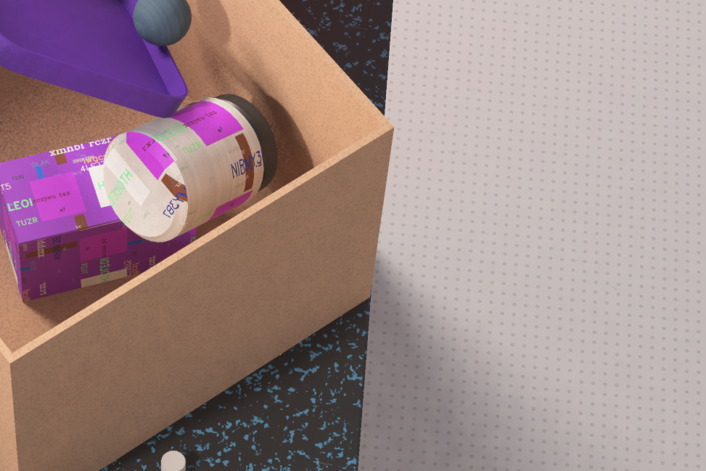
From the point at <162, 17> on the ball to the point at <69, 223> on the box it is 0.5 ft.
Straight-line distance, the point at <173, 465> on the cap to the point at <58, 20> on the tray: 1 ft.
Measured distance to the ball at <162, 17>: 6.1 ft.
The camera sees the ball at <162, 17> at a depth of 6.1 ft.
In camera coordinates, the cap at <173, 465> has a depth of 6.2 ft.
